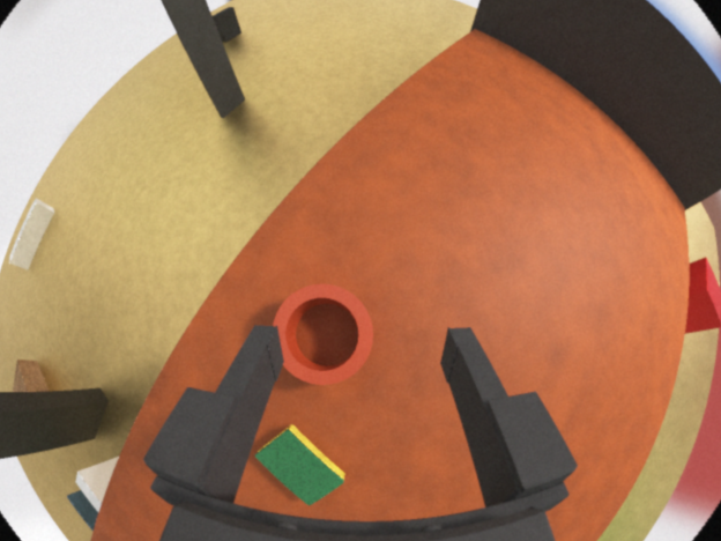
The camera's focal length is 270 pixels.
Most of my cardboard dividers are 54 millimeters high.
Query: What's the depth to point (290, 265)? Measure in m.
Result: 0.333 m
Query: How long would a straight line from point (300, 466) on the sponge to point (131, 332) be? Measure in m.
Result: 1.629 m
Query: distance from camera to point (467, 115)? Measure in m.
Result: 0.408 m
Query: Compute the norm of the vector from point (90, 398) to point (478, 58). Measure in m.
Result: 2.42 m
